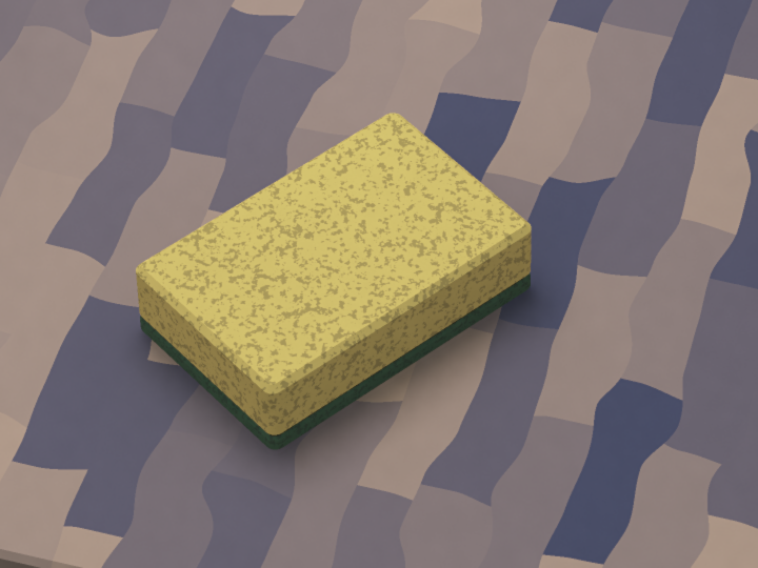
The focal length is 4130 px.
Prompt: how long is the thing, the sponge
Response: 11 centimeters

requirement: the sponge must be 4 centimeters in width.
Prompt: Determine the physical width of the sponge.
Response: 7 centimeters

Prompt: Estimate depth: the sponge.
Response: 127 centimeters

